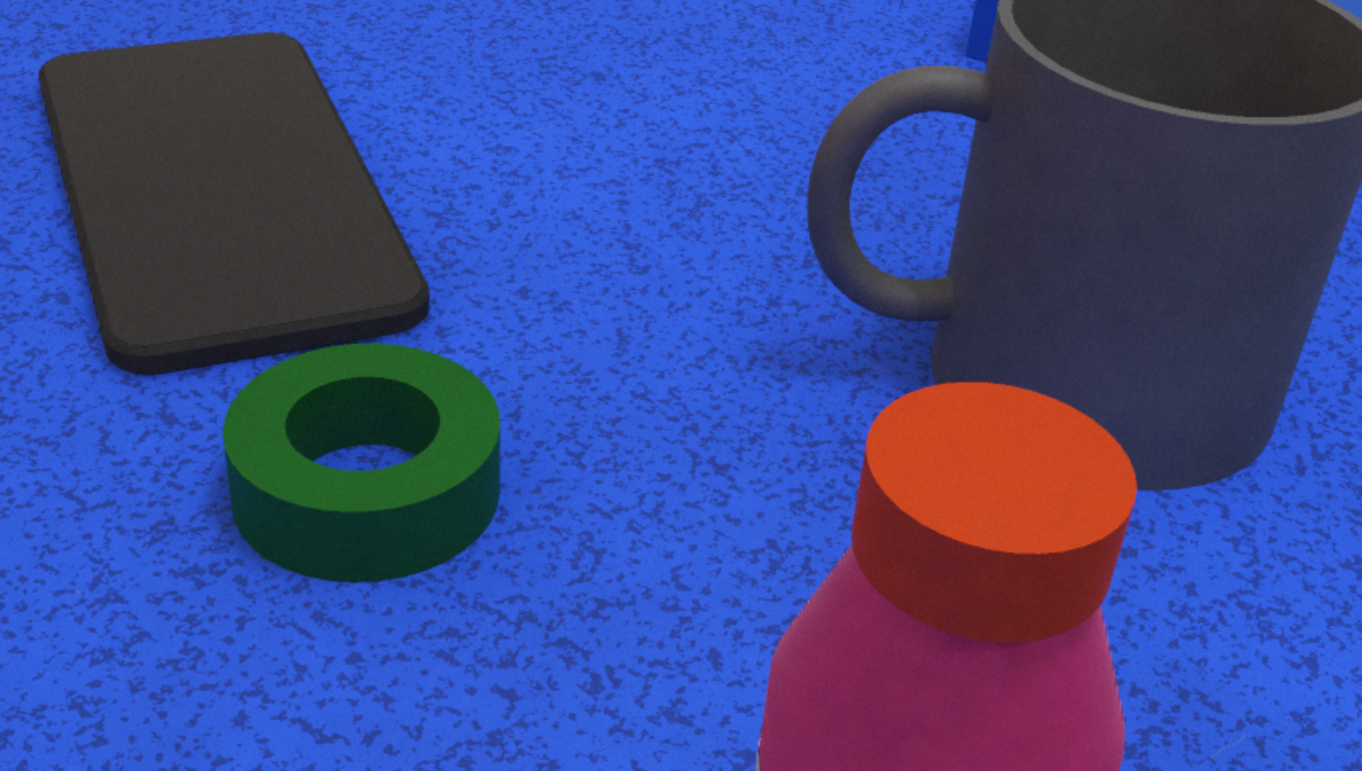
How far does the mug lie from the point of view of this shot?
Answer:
About 13.6 inches.
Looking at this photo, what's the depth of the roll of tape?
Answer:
13.1 inches or so.
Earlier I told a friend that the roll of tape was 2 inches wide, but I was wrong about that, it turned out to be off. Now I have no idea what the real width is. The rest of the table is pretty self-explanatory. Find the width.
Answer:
Around 2.1 inches across.
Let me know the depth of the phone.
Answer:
Estimated at 17.3 inches.
